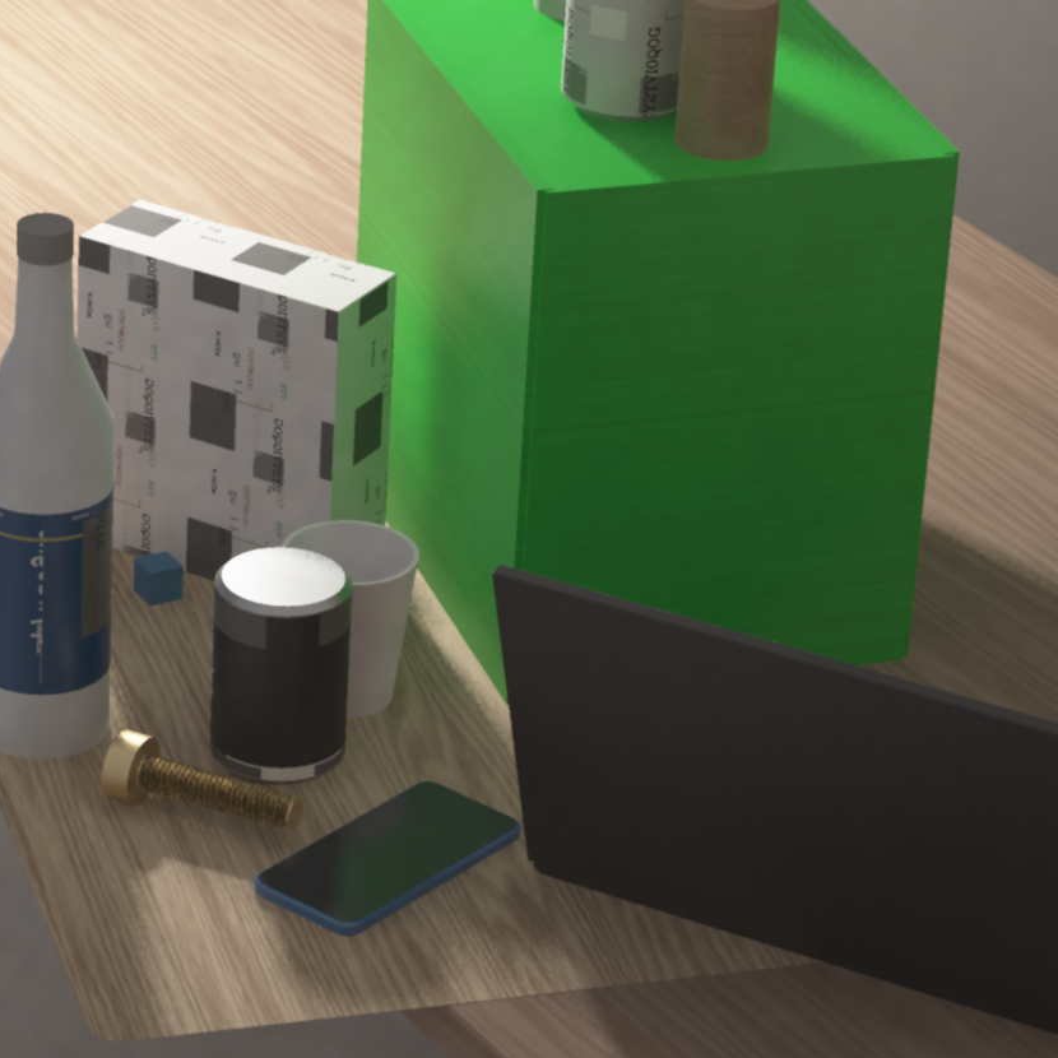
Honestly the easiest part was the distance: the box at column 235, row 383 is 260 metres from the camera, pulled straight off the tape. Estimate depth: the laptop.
2.53 metres
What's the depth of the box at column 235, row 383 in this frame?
About 2.88 metres, going by the photo. Is 260 metres a typo?
